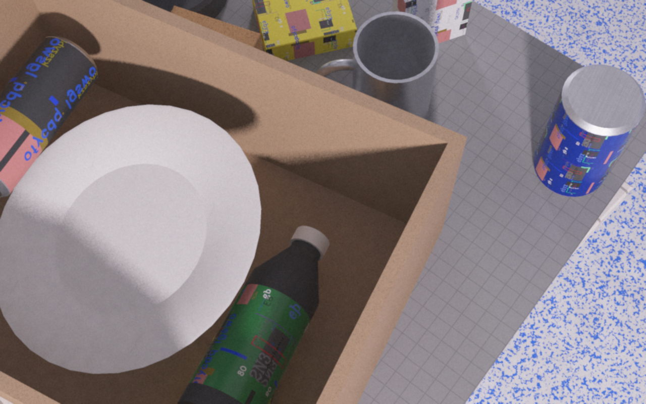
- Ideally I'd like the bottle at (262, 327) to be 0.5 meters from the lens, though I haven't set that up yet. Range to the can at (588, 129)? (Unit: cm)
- 68.6 cm
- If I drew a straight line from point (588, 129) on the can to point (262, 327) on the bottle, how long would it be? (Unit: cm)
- 29.6 cm
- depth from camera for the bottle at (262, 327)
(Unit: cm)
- 64.7 cm
